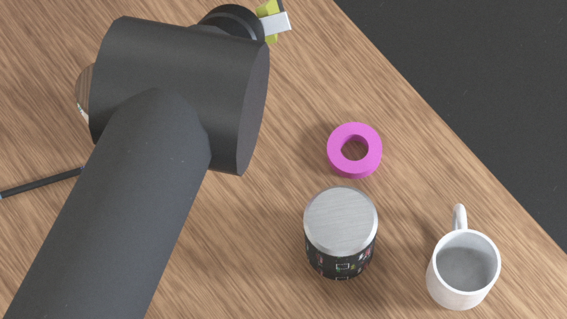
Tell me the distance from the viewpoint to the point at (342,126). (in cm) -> About 108.7 cm.
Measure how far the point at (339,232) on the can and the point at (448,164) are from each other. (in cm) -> About 19.9 cm.
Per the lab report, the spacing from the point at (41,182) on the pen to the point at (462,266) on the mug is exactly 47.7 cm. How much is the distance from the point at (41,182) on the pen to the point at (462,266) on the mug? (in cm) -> 47.7 cm.
